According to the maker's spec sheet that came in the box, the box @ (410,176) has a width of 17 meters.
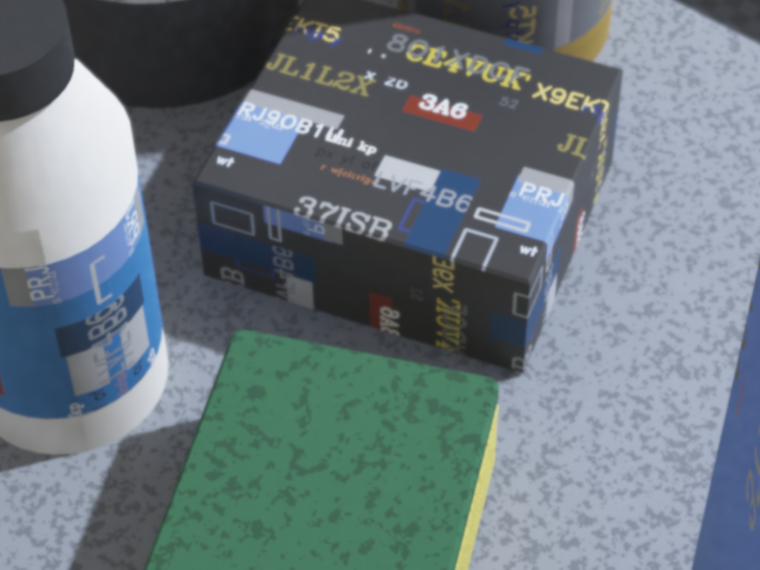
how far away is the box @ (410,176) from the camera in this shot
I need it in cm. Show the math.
17 meters can't be right, so I'll go by the picture.
Physical size ~ 9.4 cm
Edges: (233, 116), (584, 225)
Apparent size = sqrt((584 - 233)**2 + (225 - 116)**2) = 368 px
Focal length ~ 1910 px
Depth = focal length * physical size / apparent size = 1910 * 9.4 / 368 = 48.8 cm
